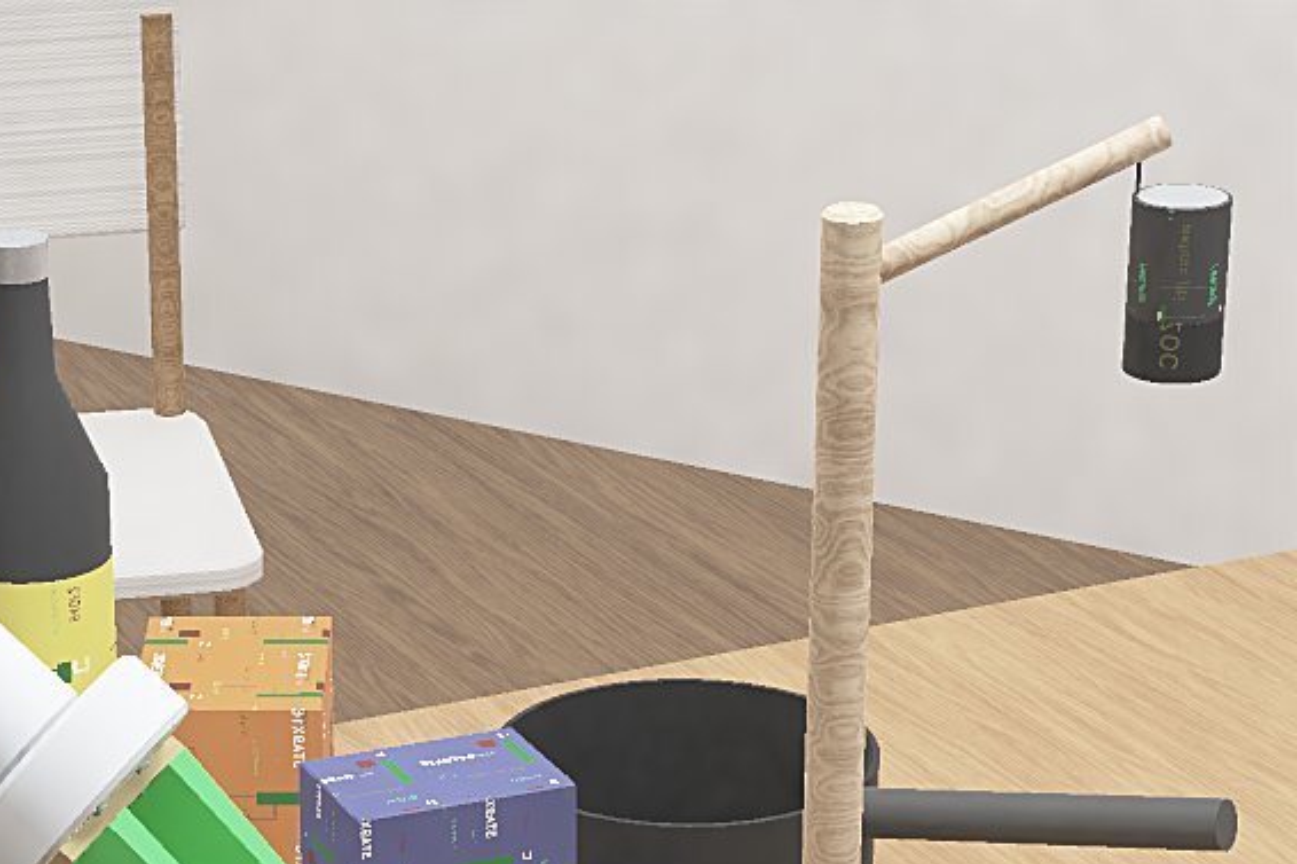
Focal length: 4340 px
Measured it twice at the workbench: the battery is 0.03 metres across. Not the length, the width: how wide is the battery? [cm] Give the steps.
Physical span = 3.0 cm (your figure)
Answer: 3.0 cm
